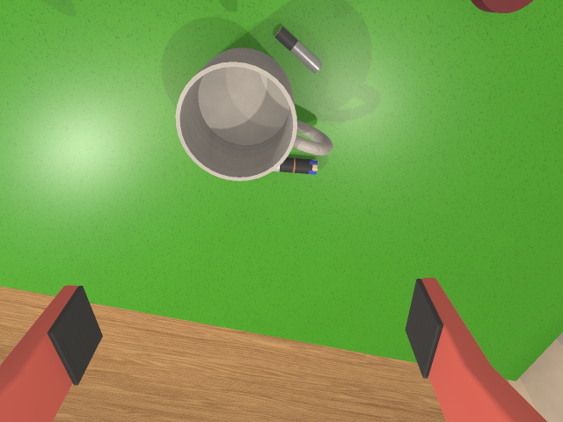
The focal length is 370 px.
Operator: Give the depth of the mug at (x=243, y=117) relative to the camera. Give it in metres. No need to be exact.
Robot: approx. 0.33 meters
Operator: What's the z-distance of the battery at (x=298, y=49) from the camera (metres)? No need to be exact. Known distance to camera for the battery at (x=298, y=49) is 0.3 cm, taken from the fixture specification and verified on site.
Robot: It looks closer to 0.3 meters, so I'd double-check that 0.3 cm.
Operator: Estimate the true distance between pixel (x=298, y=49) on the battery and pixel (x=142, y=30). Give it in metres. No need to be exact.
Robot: approx. 0.13 meters
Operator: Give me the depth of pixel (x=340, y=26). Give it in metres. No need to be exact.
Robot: approx. 0.3 meters
